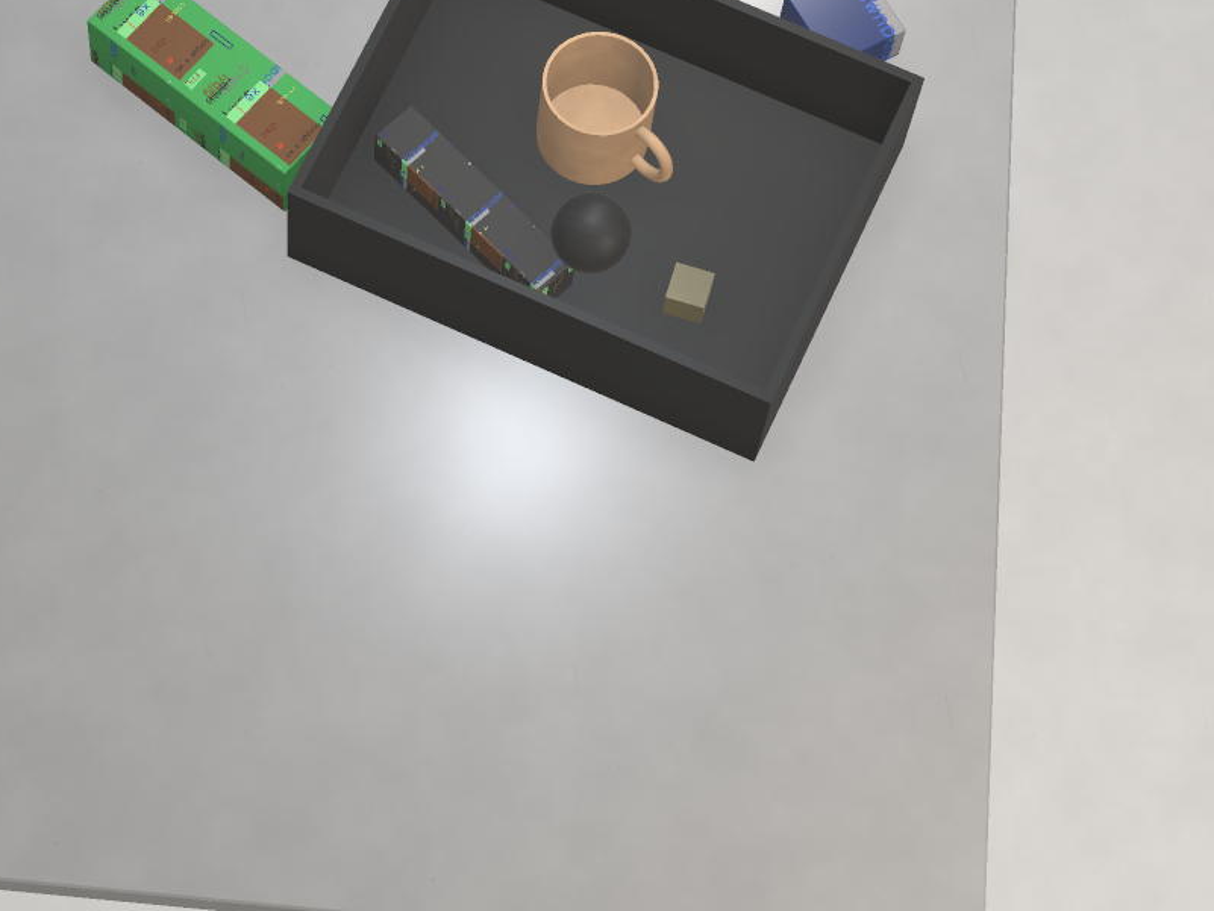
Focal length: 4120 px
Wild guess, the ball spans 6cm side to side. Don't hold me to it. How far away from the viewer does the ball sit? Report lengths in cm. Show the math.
Real span: about 6.1 cm
Endpoints: (550, 233), (631, 233)
Apparent span = 631 - 550 = 81 px
Distance from the camera = focal length * real span / apparent span = 4120 * 6.1 / 81 = 310.3 cm
